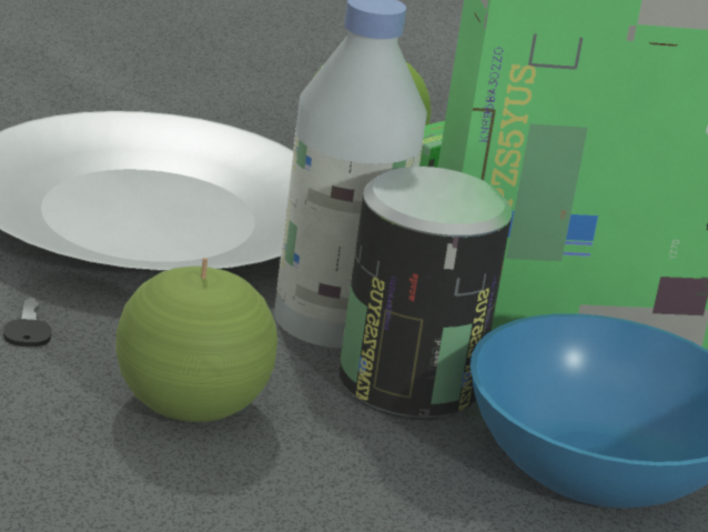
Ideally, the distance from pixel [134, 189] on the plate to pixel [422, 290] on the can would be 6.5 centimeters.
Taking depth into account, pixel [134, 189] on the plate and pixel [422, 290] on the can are 29 centimeters apart.
